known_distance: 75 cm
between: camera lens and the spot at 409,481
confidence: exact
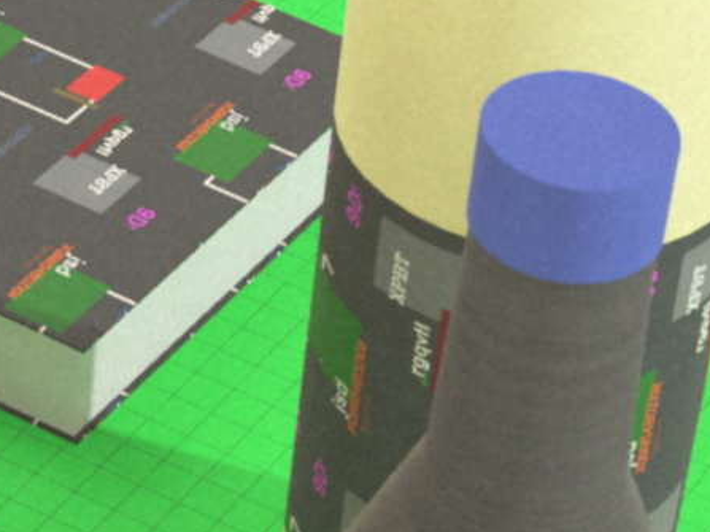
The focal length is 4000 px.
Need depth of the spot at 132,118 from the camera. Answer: 124.4 cm
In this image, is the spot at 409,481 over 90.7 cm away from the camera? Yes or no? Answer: no
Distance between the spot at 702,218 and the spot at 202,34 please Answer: 34.1 cm
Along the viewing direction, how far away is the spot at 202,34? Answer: 128.4 cm
